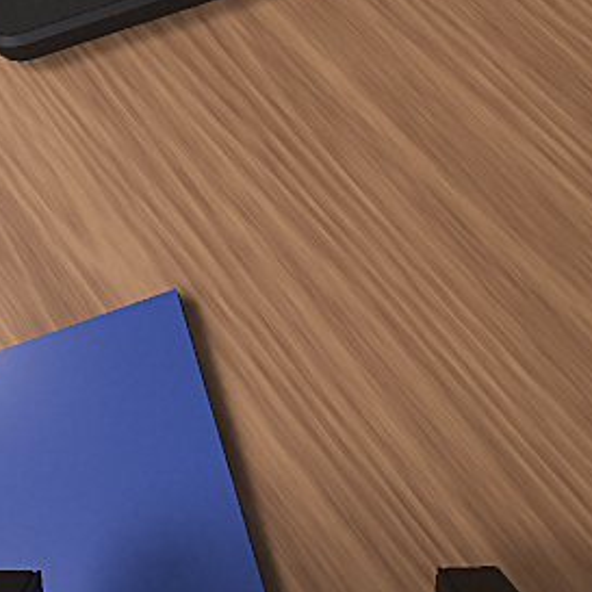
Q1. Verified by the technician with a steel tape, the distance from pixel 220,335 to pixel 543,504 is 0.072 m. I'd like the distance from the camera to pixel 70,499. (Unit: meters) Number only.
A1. 0.129

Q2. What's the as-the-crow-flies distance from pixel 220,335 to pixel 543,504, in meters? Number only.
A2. 0.072

